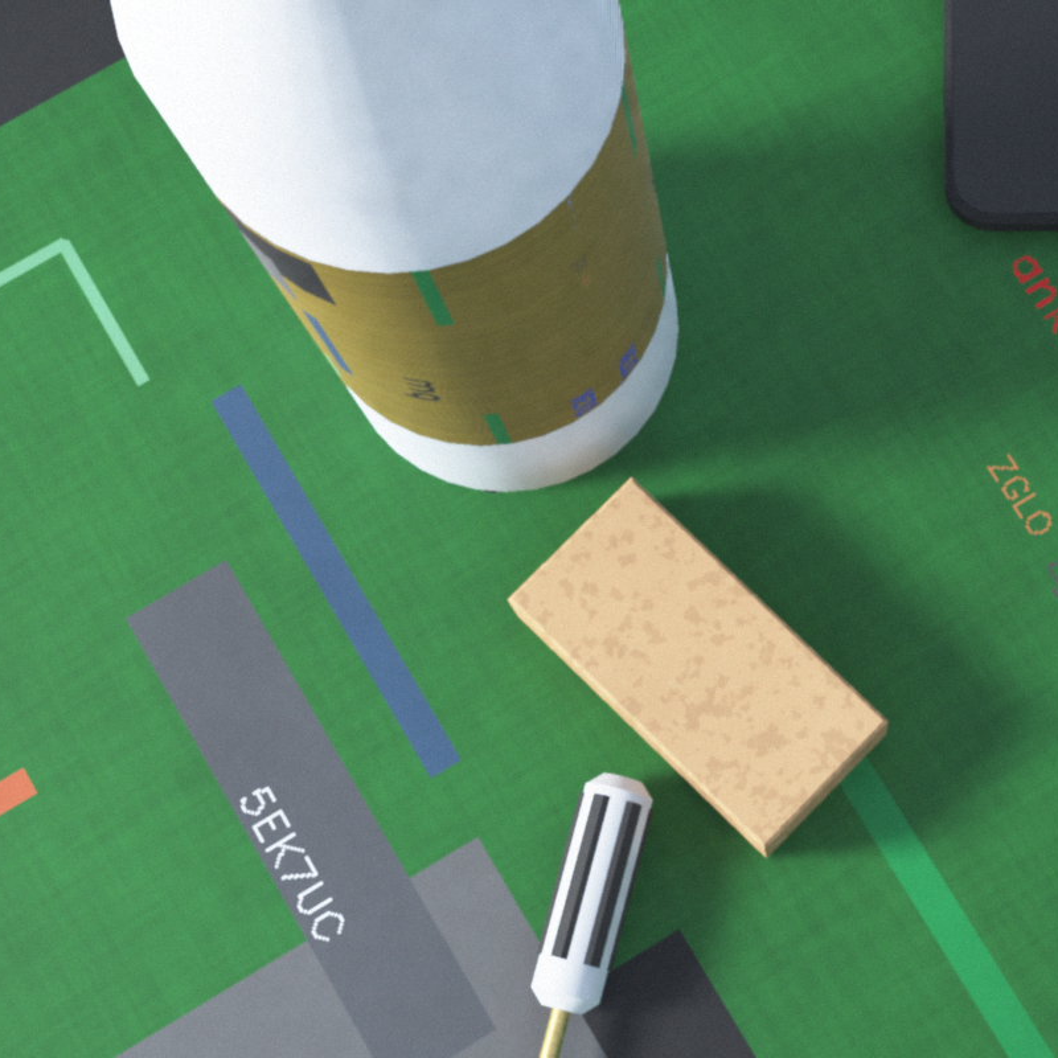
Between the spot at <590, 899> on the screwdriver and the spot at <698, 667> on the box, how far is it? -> 2.1 inches
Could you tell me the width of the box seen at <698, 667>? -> 1.5 inches
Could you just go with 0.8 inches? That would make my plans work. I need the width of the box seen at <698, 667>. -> 1.5 inches
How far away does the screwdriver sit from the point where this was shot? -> 20.2 inches
